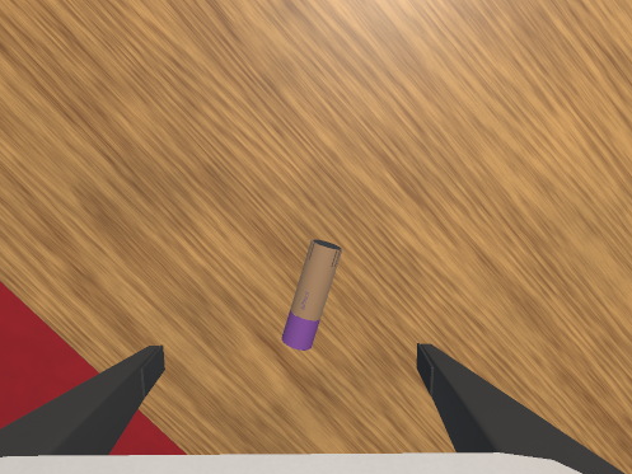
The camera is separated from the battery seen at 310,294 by 25.5 cm.
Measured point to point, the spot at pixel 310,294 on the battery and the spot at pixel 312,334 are 2.9 cm apart.
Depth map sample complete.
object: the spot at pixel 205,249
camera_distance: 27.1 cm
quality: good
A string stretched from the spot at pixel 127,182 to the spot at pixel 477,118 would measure 22.8 cm.
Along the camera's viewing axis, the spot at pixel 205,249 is 27.1 cm out.
